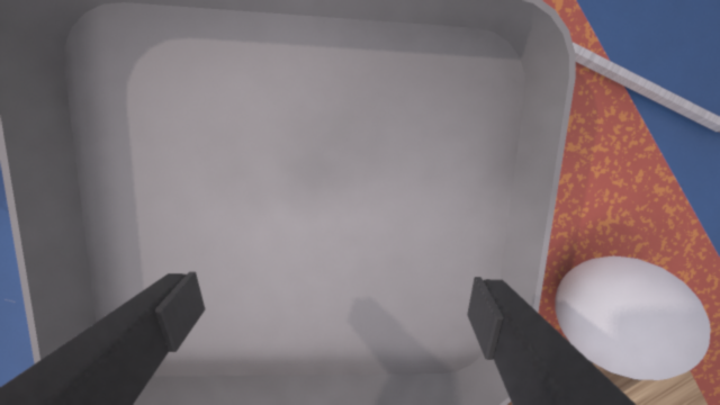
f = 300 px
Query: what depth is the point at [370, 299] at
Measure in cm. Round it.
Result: 17
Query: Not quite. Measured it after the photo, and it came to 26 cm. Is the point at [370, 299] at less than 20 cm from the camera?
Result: nope
